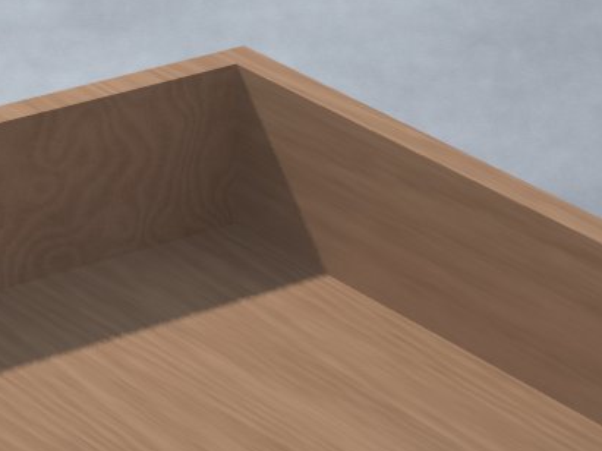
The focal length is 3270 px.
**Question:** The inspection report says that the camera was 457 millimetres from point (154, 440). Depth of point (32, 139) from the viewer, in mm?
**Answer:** 496 mm

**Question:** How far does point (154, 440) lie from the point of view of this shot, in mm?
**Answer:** 457 mm

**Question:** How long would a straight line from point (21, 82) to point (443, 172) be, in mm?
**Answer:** 133 mm

